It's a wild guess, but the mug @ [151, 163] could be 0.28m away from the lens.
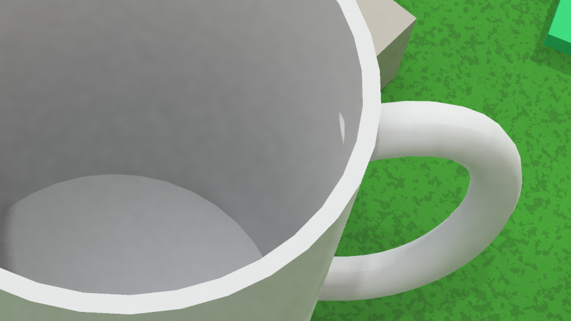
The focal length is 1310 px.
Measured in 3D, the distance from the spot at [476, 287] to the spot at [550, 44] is 0.08m.
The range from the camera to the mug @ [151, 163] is 0.31m.
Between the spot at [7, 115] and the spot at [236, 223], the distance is 0.07m.
